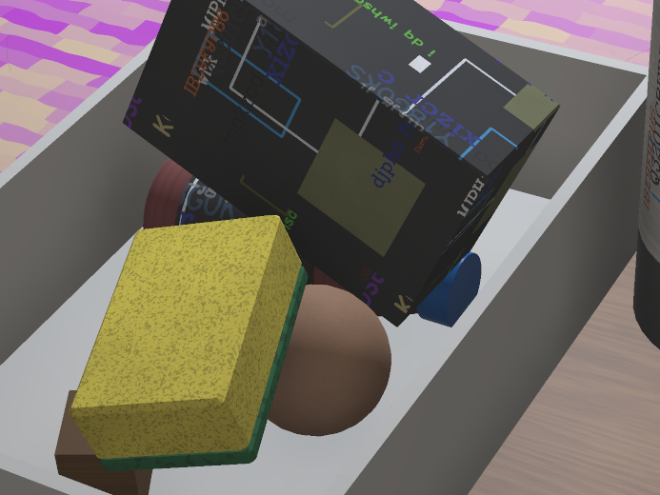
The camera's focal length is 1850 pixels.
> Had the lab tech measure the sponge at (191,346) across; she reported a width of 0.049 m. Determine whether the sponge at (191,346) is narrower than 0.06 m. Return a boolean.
True
